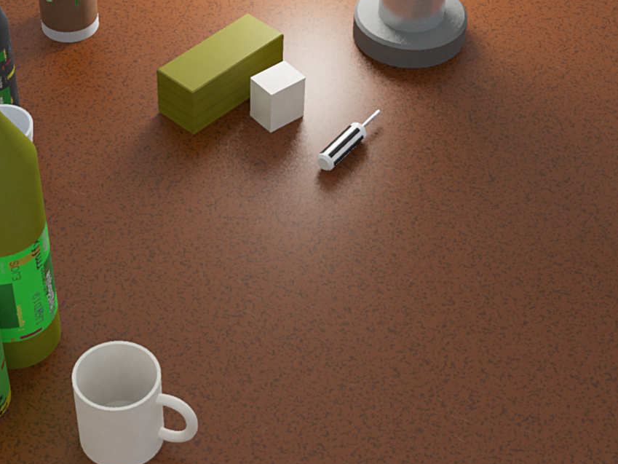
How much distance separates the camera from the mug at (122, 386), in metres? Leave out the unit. 1.31
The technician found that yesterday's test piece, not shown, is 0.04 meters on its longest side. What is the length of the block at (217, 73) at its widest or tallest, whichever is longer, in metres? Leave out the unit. 0.16
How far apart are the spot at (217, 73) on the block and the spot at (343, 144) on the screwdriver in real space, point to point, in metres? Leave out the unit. 0.16
